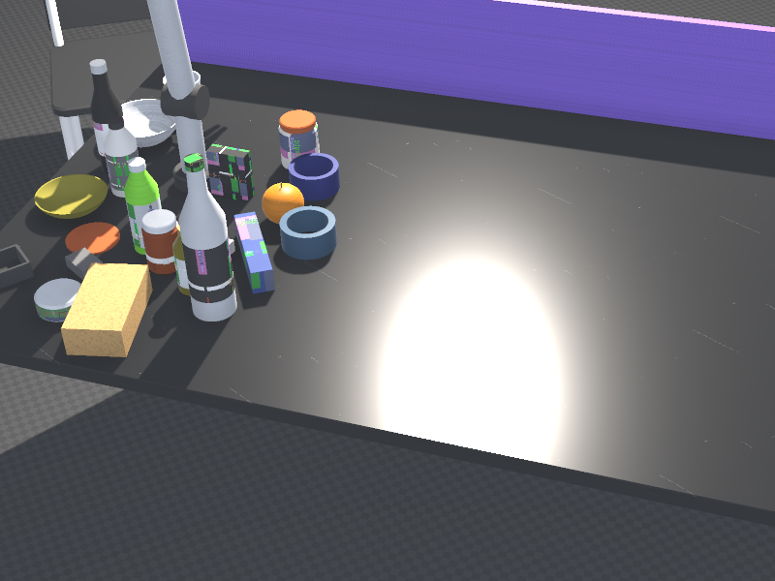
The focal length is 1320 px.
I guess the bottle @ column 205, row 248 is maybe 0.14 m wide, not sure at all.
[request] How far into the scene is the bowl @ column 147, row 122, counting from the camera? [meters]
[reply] 2.75 m
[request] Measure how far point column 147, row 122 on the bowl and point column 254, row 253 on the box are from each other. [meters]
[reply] 0.59 m
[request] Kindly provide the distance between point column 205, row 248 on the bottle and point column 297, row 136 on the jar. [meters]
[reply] 0.48 m
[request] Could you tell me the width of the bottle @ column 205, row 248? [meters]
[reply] 0.07 m
